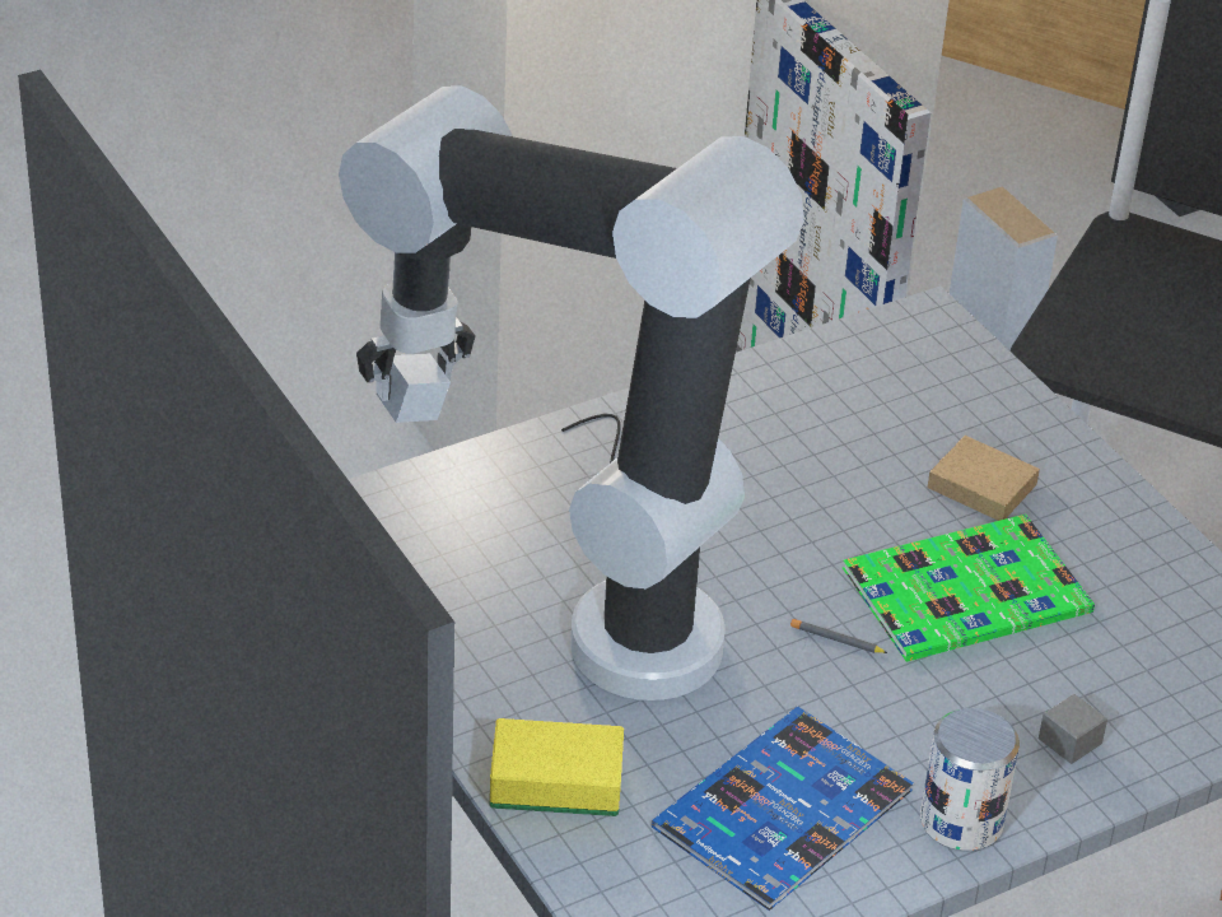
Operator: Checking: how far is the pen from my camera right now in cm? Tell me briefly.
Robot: I'd estimate 272 centimetres.
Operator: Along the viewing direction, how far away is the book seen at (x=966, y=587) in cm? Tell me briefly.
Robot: It's roughly 277 centimetres from the lens.
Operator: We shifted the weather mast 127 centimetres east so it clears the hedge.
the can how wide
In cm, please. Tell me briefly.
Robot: 7 centimetres wide.
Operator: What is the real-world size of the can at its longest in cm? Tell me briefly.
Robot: It's about 12 centimetres long.
